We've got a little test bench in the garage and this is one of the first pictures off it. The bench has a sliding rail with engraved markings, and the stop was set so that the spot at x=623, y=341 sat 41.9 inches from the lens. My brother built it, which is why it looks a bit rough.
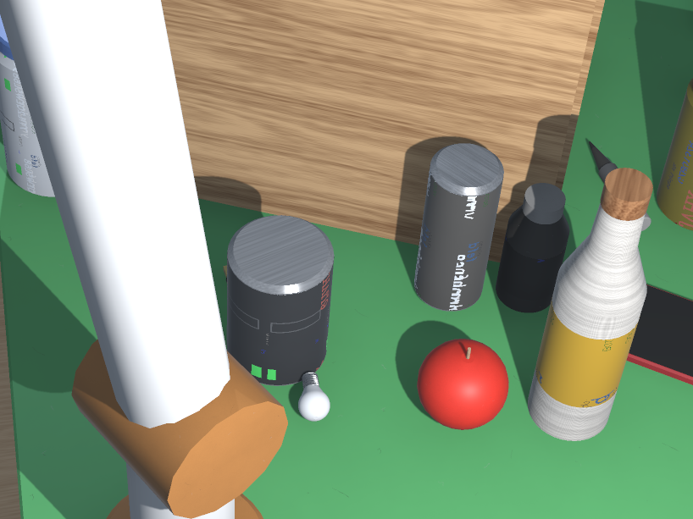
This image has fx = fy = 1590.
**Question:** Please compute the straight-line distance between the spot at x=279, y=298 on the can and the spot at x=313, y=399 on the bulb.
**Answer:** Around 3.4 inches.

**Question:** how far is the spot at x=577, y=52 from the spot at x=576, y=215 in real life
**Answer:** Around 9.2 inches.

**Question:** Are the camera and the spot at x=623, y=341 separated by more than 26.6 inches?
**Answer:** Yep.

